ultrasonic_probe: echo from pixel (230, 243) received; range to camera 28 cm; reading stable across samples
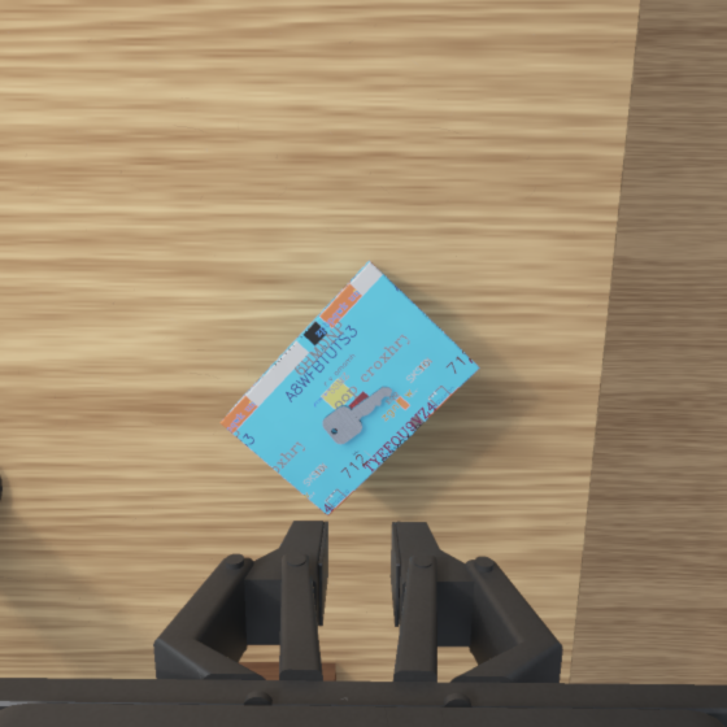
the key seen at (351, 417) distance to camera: 23.4 cm
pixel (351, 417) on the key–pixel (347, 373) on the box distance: 2 cm
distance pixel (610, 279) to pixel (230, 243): 20.7 cm
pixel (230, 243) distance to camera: 28 cm
